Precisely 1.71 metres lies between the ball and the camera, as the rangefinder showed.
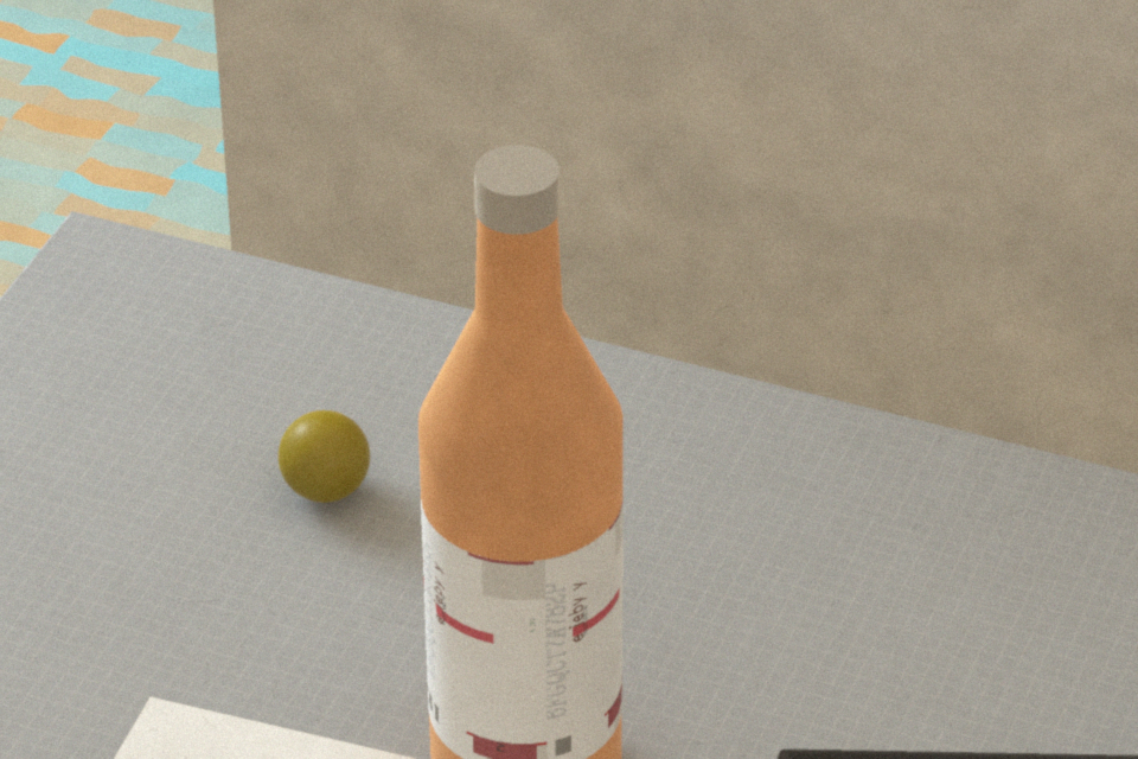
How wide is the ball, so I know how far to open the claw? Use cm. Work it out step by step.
Distance ≈ 171.0 cm (from the question)
Opposite edges: (291, 488), (356, 424)
Size in the image = sqrt((356 - 291)^2 + (488 - 424)^2) = 91 px
Focal length ≈ 3990 px
Actual size = distance * size in the image / focal length = 171.0 * 91 / 3990 = 3.9 cm
